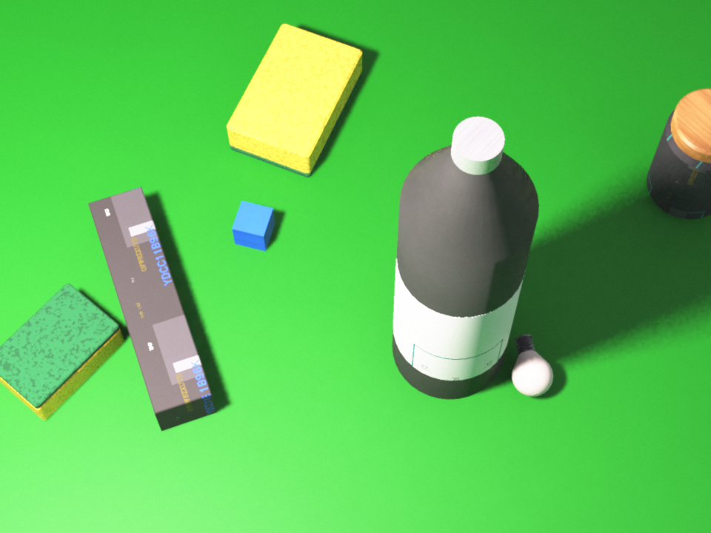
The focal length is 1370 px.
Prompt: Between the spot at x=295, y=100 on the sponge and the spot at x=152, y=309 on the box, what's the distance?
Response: Approx. 21.9 centimeters

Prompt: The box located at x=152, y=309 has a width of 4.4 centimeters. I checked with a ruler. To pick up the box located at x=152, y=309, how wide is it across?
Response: 4.4 centimeters

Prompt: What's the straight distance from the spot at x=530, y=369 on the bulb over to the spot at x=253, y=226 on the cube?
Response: Approx. 24.9 centimeters

